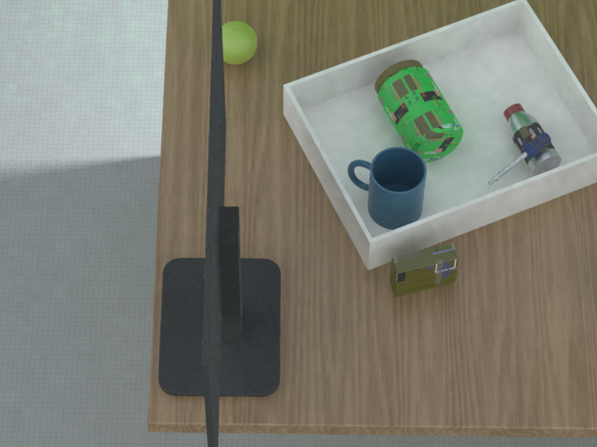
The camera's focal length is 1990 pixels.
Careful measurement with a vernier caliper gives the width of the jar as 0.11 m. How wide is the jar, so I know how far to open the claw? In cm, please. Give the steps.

Actual size = 11.0 cm (given)
There's nothing to calculate: the width is 11.0 cm.
